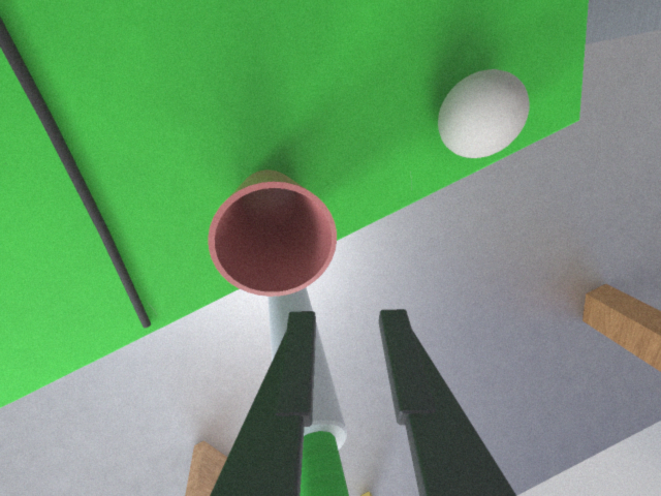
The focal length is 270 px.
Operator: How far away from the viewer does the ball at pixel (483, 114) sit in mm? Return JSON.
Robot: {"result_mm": 173}
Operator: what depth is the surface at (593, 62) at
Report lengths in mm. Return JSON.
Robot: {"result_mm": 982}
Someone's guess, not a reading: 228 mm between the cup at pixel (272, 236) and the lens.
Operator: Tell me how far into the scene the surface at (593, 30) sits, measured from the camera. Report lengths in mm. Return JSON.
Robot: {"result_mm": 465}
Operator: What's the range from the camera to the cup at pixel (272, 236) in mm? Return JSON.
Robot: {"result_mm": 210}
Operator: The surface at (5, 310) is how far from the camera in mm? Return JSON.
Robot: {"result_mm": 206}
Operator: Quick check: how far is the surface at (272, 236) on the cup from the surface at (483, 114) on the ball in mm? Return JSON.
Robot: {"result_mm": 164}
